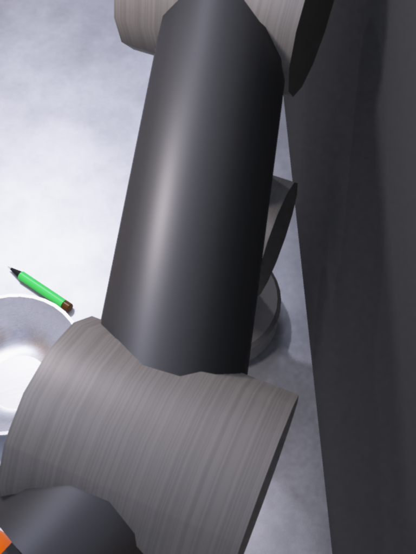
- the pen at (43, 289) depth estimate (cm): 78.2
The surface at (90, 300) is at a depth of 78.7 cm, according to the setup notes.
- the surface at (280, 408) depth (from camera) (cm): 33
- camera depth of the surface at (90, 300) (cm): 78.7
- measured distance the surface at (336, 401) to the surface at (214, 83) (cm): 32.4
